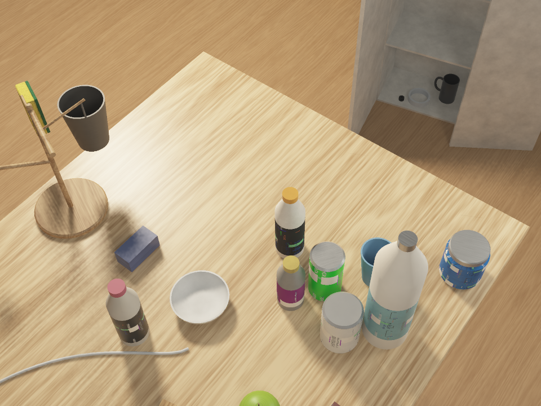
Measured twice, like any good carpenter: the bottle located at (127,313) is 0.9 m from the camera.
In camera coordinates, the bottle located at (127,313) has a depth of 0.9 m.
